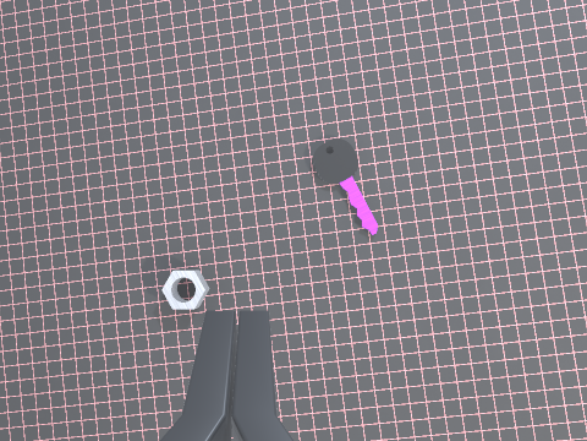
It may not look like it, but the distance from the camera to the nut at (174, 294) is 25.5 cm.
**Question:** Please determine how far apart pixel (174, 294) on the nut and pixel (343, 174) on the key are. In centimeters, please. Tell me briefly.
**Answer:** Straight line: 10.6 cm.

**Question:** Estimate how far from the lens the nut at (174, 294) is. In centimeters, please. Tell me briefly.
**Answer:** According to the information above, 25.5 cm.

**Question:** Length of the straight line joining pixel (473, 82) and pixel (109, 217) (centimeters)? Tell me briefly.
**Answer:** Straight line: 20.4 cm.

